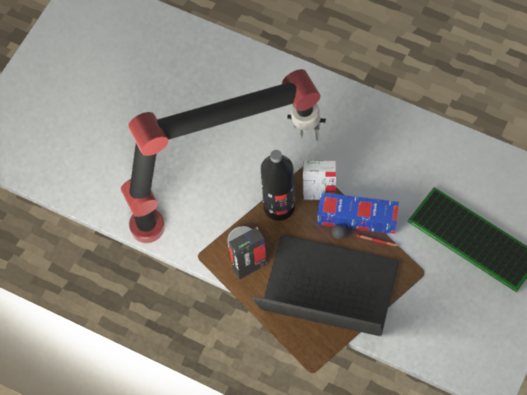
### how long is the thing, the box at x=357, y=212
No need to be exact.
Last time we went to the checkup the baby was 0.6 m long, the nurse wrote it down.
Roughly 0.2 m.

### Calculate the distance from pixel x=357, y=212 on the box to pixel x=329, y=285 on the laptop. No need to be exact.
Somewhere around 0.2 m.

